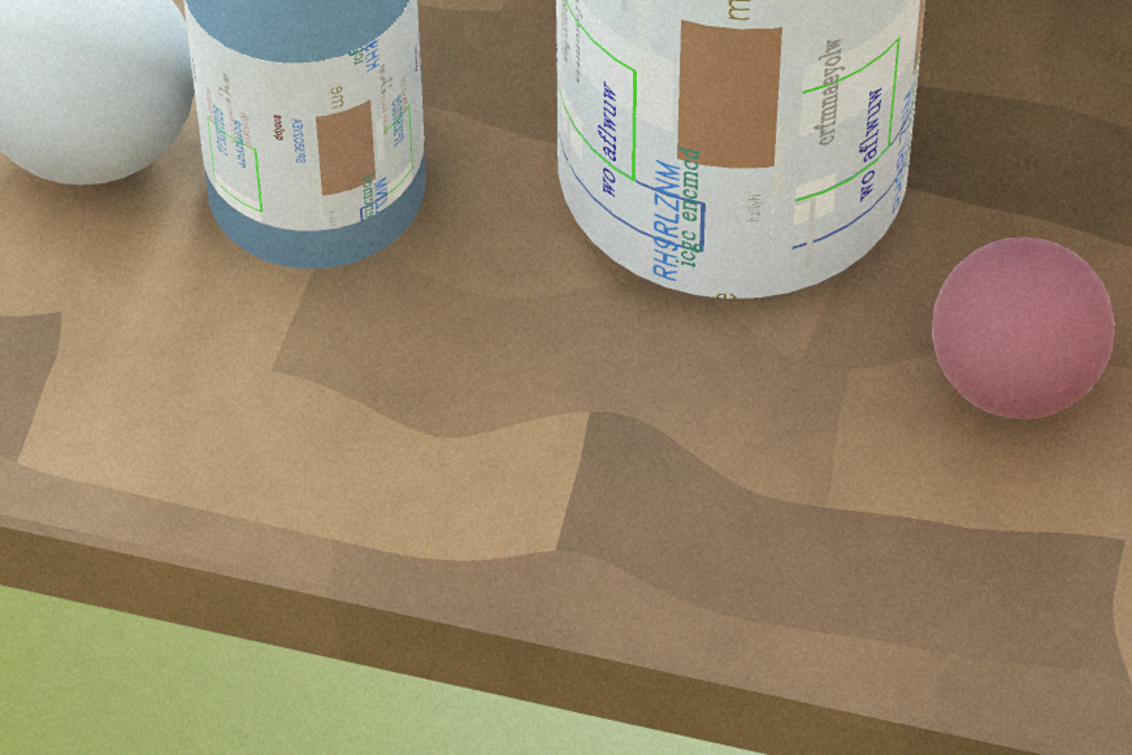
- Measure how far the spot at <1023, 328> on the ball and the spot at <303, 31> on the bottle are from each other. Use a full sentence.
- Measured point to point, the spot at <1023, 328> on the ball and the spot at <303, 31> on the bottle are 178 millimetres apart.
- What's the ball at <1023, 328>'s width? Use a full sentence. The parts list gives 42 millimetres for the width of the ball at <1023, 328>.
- The width of the ball at <1023, 328> is 42 millimetres.
